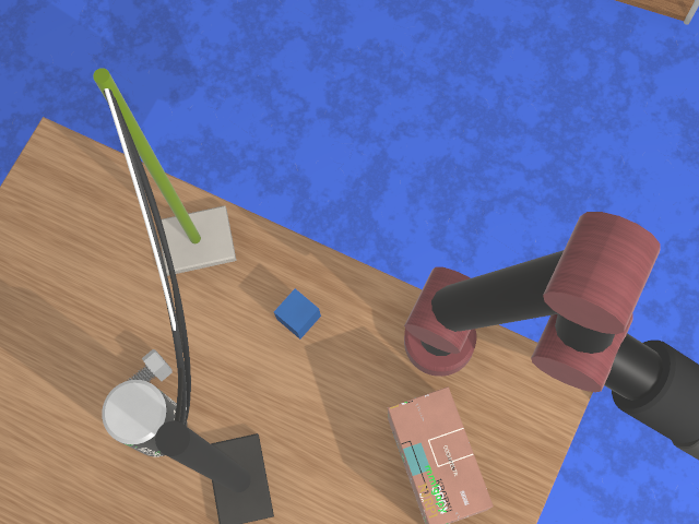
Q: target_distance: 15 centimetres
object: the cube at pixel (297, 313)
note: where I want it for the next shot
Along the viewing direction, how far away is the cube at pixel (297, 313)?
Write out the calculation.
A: True size ≈ 4.2 cm
Opposite edges: (283, 302), (311, 326)
Apparent size = √((311 - 283)² + (326 - 302)²) = 37 px
Focal length ≈ 1030 px
Depth = focal length · true size / apparent size = 1030 · 4.2 / 37 = 116.9 cm
